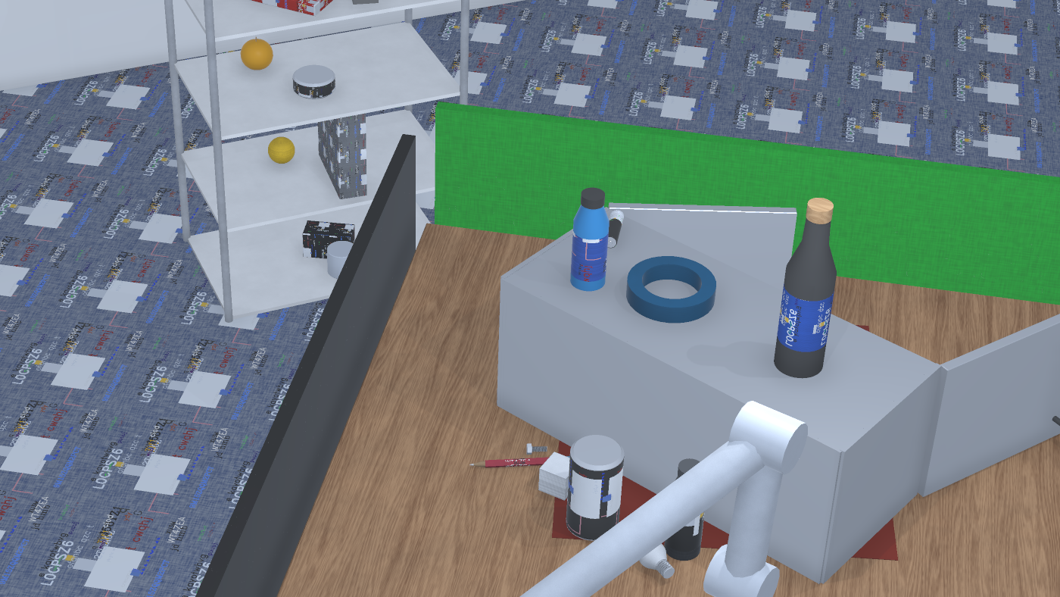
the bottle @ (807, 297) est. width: 0.06 metres
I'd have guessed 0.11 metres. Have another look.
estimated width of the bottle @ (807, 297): 0.06 metres
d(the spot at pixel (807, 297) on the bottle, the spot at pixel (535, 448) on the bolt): 0.45 metres
